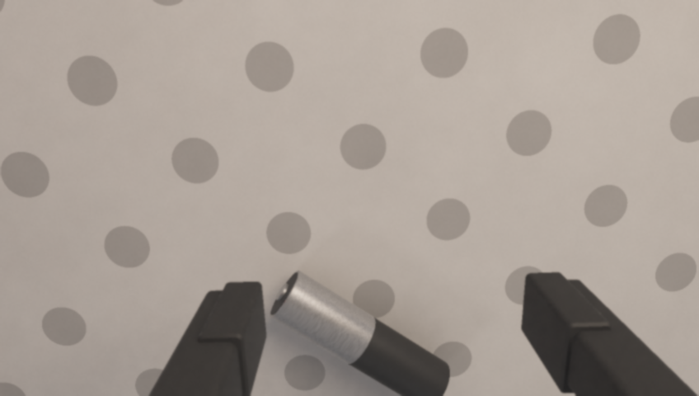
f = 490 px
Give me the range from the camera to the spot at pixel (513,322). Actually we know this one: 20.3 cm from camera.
20.3 cm
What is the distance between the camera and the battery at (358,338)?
18 cm
